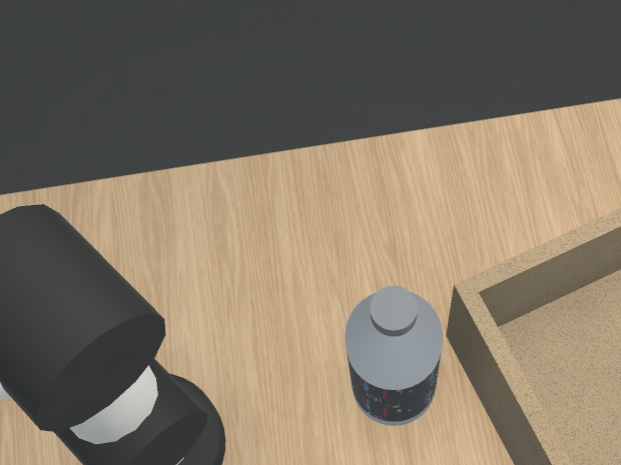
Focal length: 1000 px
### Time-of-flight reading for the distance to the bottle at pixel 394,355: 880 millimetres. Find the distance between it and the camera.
880 millimetres

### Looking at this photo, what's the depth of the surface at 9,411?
1103 millimetres

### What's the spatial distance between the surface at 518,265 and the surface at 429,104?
1292 millimetres

